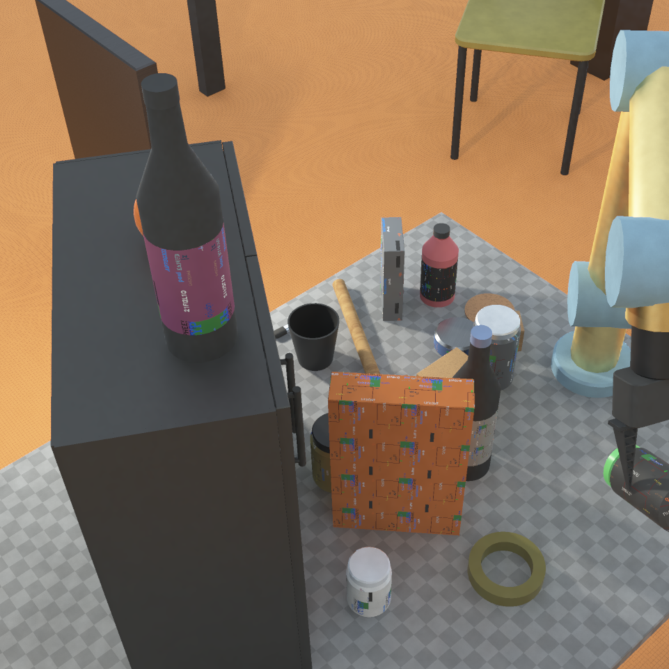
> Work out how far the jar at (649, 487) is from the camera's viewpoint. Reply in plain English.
Depth: 1242 millimetres.
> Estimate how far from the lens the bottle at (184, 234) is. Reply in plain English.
I'd say 895 millimetres.
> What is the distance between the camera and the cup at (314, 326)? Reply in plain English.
Somewhere near 1786 millimetres.
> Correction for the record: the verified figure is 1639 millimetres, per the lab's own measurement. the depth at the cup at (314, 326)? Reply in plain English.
It's 1639 millimetres.
